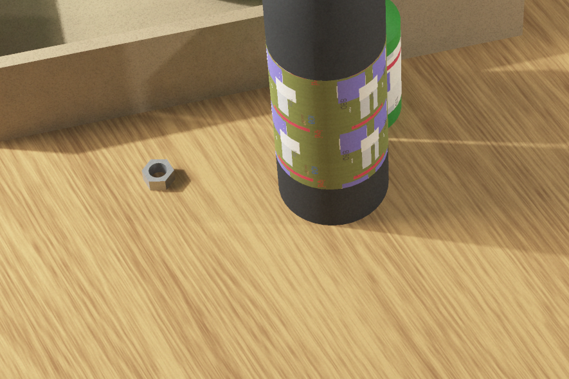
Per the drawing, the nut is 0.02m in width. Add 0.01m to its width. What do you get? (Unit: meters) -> That comes to 0.03m.
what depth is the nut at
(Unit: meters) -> 1.27m from the camera.
